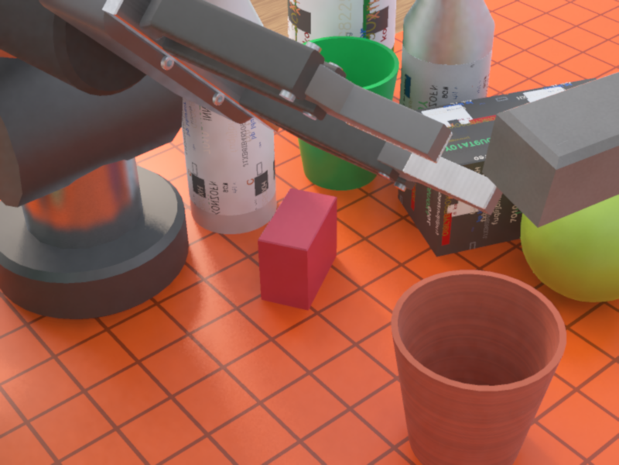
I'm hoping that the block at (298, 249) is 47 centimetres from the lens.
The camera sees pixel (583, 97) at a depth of 26.9 centimetres.
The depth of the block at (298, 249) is 53.7 centimetres.
